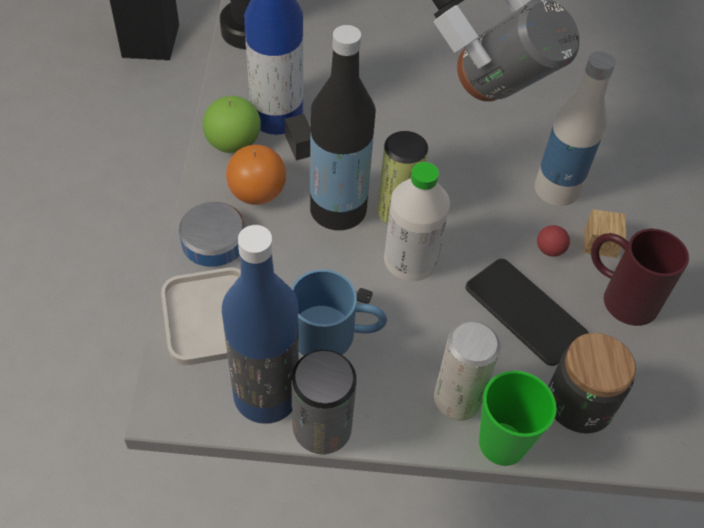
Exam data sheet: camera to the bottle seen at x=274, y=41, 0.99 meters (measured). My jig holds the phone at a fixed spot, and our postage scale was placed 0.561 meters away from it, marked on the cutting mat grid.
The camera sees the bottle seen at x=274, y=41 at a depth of 0.99 meters.
